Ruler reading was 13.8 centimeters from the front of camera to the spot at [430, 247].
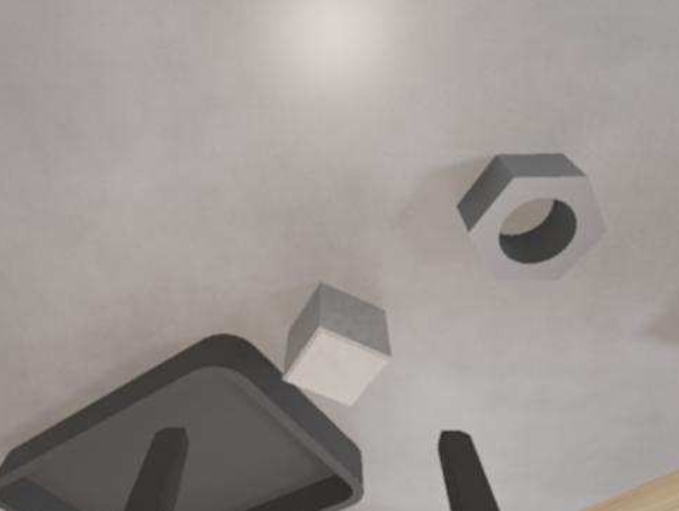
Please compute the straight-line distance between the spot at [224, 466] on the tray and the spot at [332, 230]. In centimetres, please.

~11.1 centimeters

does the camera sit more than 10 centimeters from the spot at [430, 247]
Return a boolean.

True

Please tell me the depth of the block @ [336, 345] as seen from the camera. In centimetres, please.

~12.8 centimeters

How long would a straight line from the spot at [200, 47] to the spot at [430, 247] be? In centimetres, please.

~7.7 centimeters

